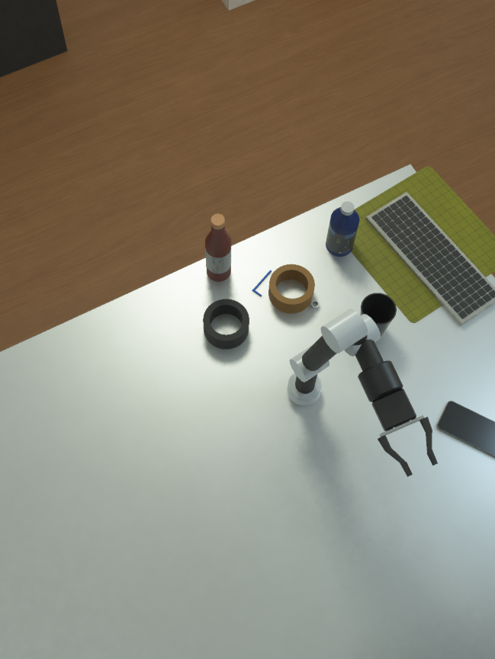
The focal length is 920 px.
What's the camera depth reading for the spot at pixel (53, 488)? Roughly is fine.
2 m.

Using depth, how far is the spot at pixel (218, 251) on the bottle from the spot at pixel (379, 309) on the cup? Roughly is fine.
I'd say 0.4 m.

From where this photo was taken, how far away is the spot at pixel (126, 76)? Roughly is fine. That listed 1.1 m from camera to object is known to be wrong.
I'd estimate 3.5 m.

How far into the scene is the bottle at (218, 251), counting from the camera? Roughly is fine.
I'd say 2.1 m.

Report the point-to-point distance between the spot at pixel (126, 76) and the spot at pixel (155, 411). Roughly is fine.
It comes to 1.9 m.

